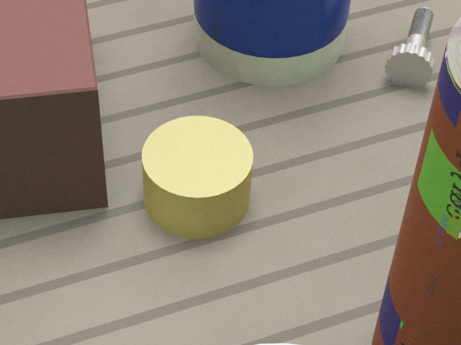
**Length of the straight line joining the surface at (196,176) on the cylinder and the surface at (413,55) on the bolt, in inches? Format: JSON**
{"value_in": 4.3}

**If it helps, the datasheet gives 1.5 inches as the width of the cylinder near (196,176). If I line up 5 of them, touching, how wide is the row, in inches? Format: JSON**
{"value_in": 7.5}

